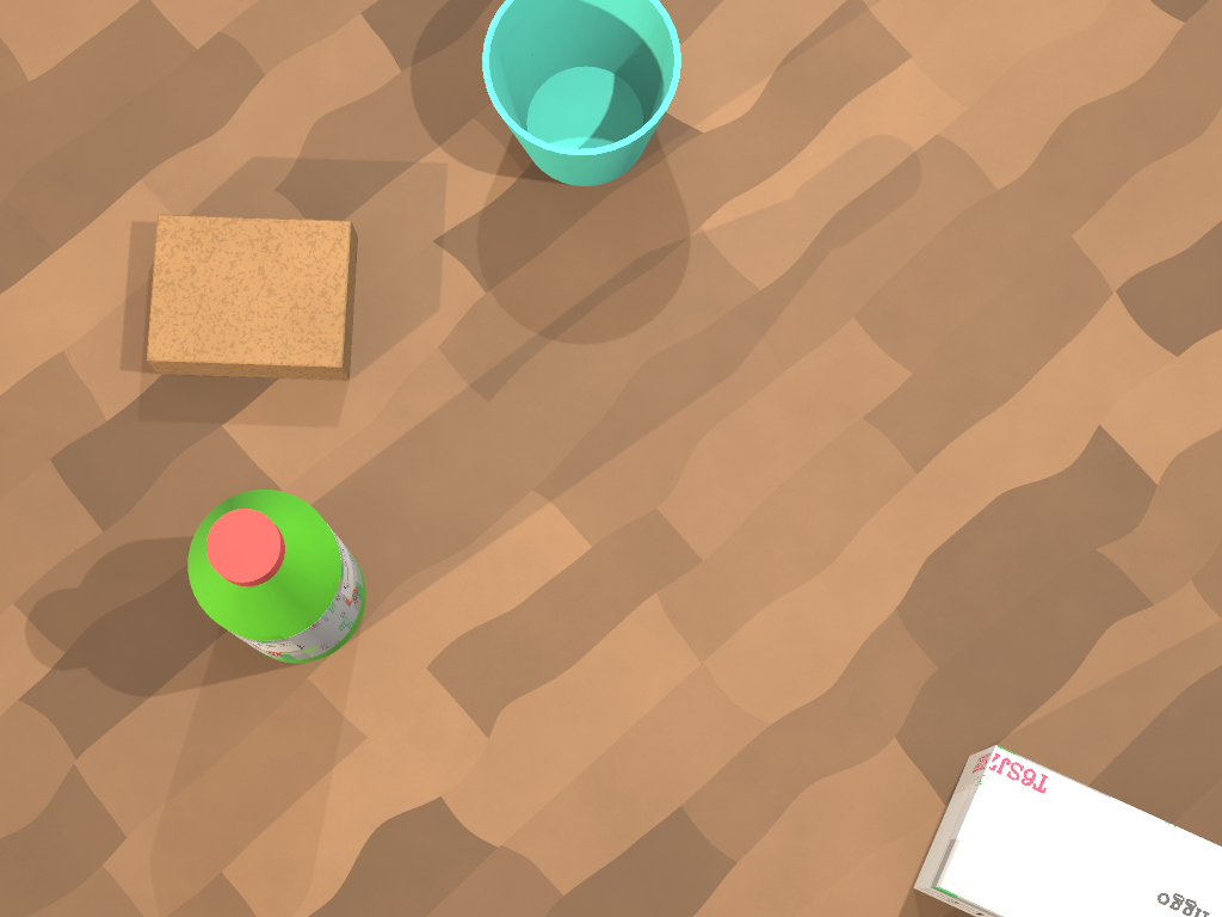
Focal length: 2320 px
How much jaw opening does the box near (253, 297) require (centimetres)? The box near (253, 297): about 9.5 centimeters.
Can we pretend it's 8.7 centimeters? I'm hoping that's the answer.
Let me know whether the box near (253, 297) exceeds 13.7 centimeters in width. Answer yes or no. No
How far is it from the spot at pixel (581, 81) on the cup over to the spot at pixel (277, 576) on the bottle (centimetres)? 31.9 centimeters or so.
